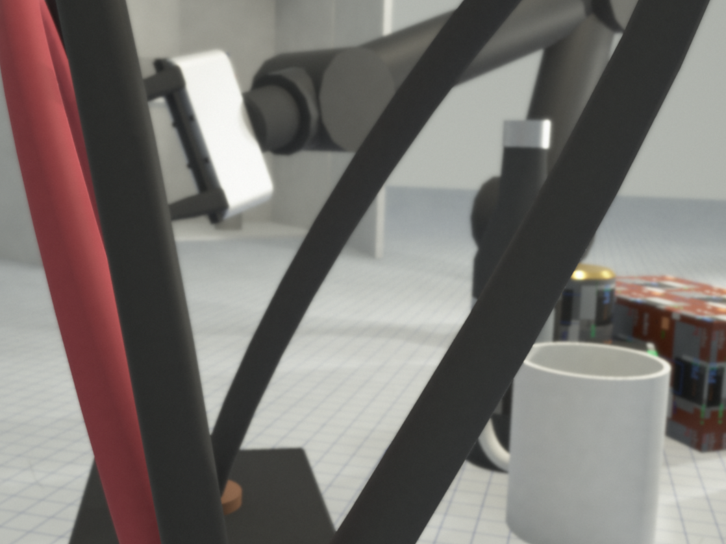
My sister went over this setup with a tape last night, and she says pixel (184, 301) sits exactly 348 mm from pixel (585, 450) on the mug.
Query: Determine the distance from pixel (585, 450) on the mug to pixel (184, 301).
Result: 348 mm.
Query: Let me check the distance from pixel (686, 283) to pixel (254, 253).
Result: Approx. 998 mm.
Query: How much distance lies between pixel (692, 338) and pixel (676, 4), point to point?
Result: Approx. 494 mm.
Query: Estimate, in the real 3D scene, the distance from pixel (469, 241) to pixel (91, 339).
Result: Approx. 1865 mm.
